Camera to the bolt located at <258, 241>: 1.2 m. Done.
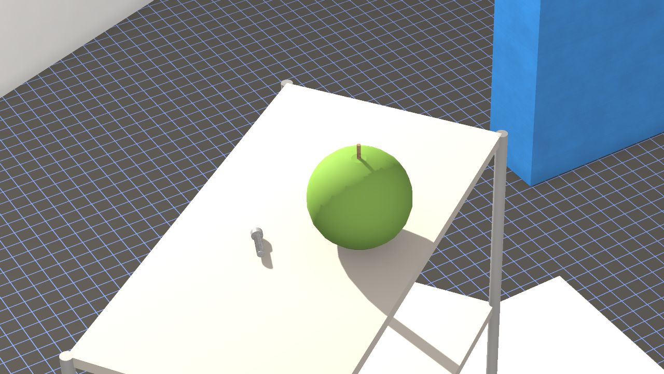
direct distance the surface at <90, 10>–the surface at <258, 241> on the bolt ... 3.085 m.
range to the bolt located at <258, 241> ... 1.2 m.
